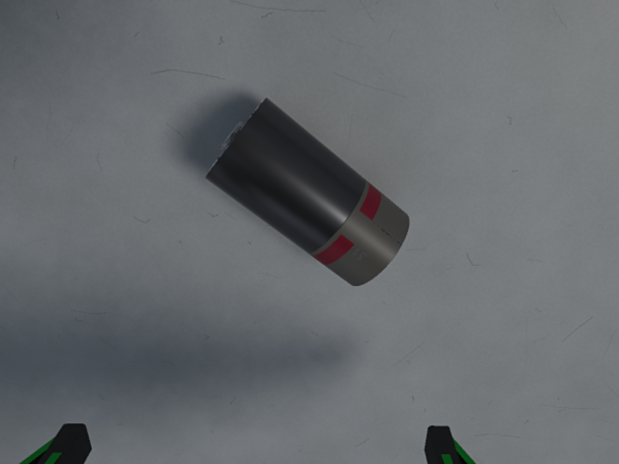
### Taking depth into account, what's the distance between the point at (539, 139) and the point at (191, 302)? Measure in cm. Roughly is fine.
12

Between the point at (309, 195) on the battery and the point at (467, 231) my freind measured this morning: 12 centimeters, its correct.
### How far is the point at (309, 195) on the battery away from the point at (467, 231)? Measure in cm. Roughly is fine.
12

